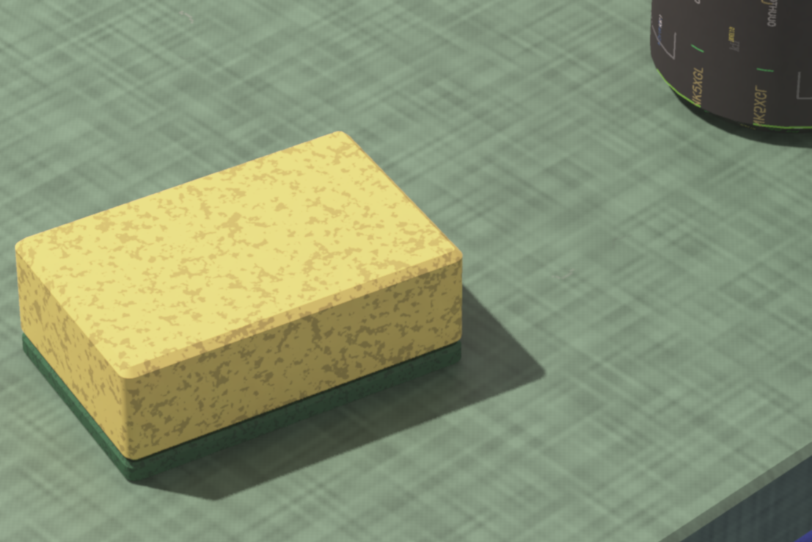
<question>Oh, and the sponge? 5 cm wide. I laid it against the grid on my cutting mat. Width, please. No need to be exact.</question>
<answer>5 cm, as you mentioned.</answer>
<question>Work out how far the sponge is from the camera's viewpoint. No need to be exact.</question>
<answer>72 cm from the camera.</answer>
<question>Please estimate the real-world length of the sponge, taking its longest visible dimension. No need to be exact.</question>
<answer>8 cm end to end.</answer>
